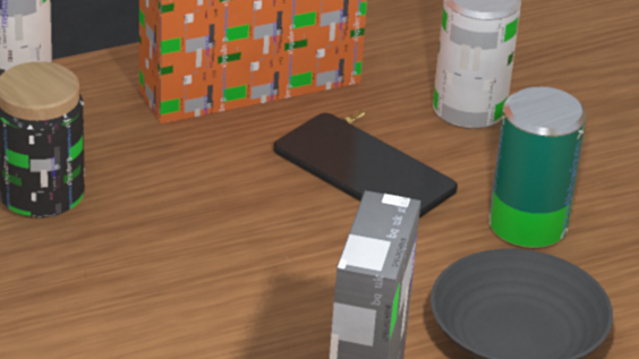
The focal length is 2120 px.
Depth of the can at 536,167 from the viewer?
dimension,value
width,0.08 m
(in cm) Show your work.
Physical size = 8.0 cm (as stated)
Edges: (497, 161), (577, 174)
Apparent size = √((577 − 497)² + (174 − 161)²) = 81 px
Distance from the camera = focal length × physical size / apparent size = 2120 × 8.0 / 81 = 209.4 cm
